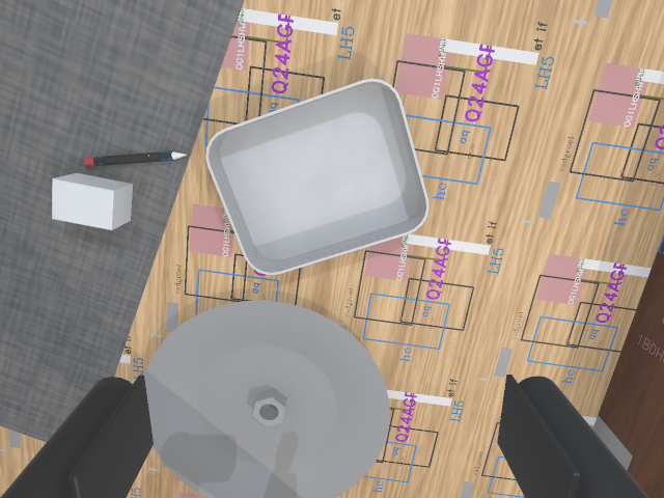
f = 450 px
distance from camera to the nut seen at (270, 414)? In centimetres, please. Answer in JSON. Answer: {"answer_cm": 49}
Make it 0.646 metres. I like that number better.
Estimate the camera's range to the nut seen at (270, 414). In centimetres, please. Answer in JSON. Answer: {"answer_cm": 49}
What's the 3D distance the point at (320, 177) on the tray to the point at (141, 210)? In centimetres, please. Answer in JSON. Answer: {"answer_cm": 17.6}
